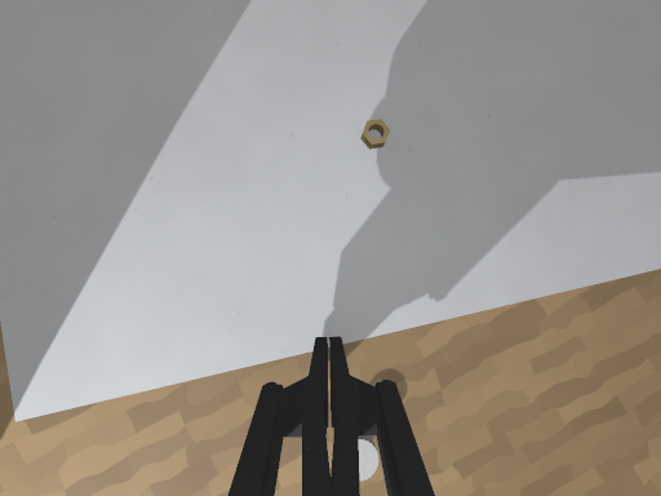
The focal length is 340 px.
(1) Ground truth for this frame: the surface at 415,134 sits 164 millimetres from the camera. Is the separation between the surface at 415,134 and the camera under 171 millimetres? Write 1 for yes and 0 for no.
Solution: 1
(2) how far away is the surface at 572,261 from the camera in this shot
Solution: 165 millimetres.
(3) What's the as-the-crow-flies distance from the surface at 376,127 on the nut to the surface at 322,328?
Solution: 97 millimetres.
